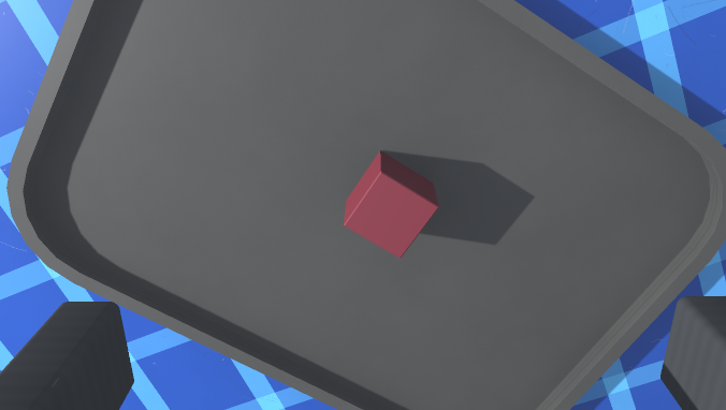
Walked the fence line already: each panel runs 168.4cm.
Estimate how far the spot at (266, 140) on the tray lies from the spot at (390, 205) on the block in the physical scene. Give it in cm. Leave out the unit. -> 6.4
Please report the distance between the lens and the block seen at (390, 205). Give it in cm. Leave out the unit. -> 23.6
